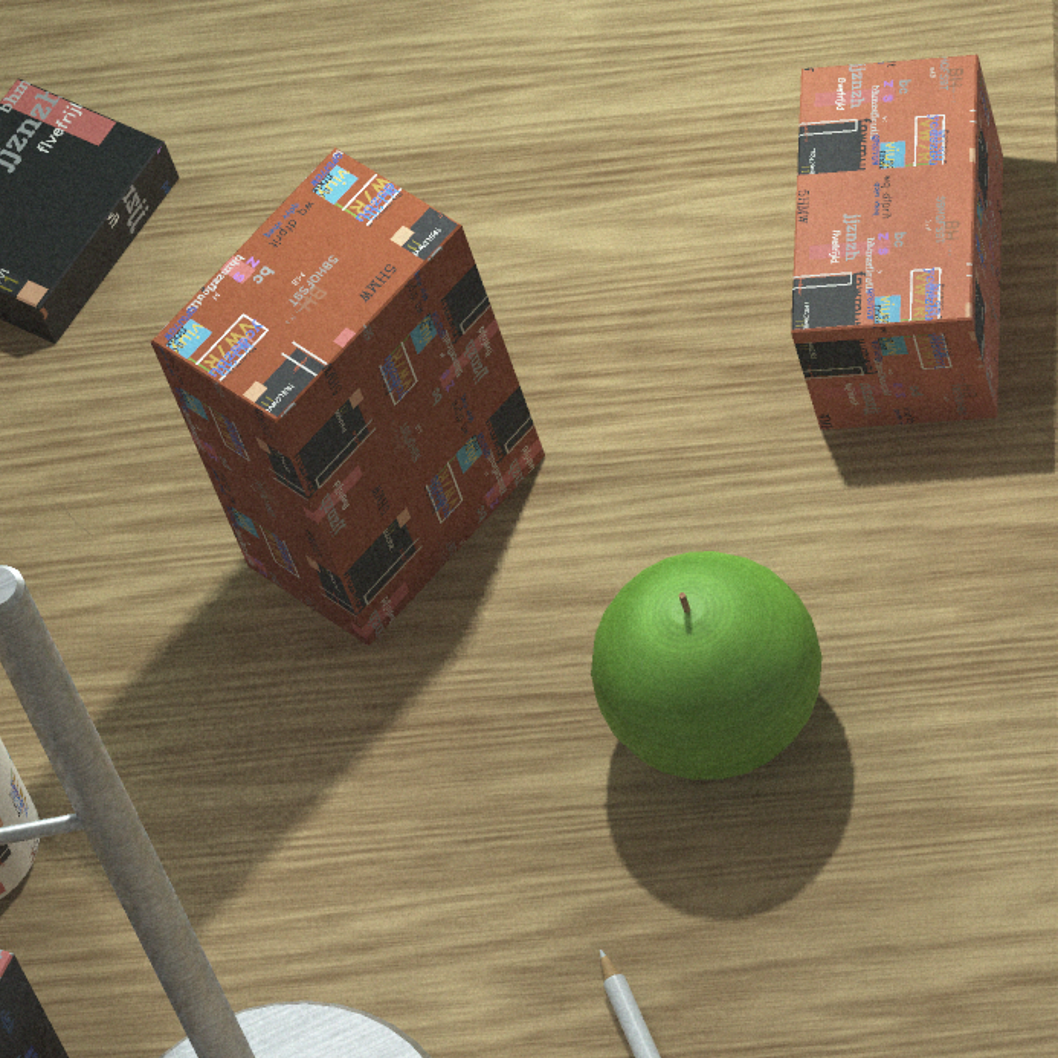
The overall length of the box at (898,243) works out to 0.4 ft.
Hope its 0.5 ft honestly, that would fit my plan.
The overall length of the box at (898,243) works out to 0.4 ft.
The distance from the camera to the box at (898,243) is 8.8 ft.
